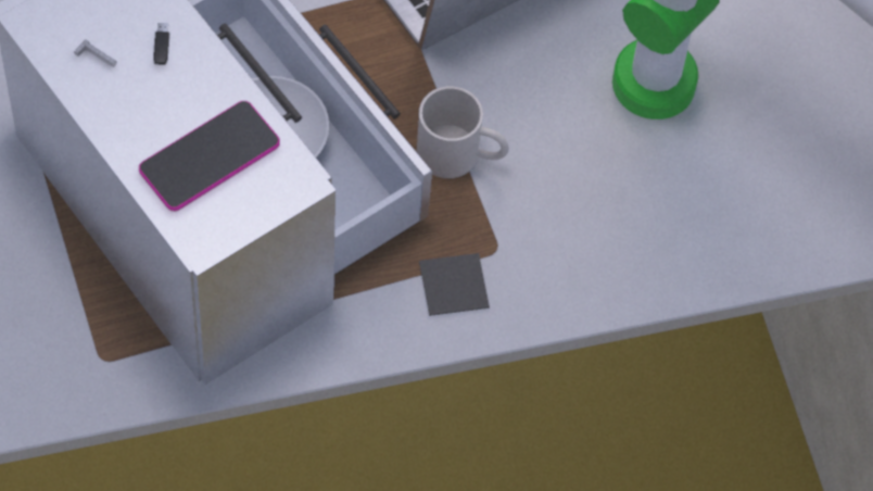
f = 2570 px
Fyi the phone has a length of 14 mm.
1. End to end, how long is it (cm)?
Roughly 14 cm. The 14 mm figure must have the wrong number or unit.
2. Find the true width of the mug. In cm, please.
9 cm
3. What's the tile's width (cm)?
7 cm
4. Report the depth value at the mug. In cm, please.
308 cm
